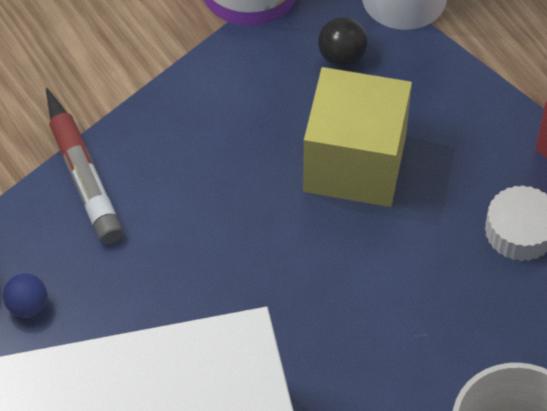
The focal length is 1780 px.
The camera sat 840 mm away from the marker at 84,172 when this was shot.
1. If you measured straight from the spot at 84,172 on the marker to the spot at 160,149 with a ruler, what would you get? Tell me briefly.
43 mm
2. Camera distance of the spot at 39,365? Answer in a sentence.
The depth is 726 mm.
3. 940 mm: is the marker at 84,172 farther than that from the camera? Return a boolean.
false
